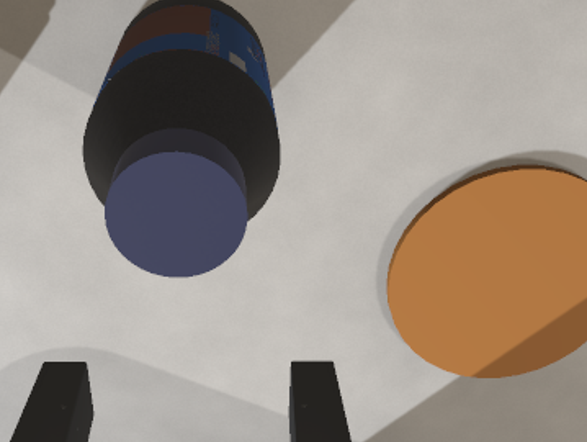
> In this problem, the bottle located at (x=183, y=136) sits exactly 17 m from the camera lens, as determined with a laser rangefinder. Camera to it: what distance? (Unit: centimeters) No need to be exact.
Roughly 17 cm. The 17 m figure must have the wrong number or unit.
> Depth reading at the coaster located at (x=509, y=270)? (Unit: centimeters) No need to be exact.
About 30 cm
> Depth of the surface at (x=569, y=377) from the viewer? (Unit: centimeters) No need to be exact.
About 33 cm
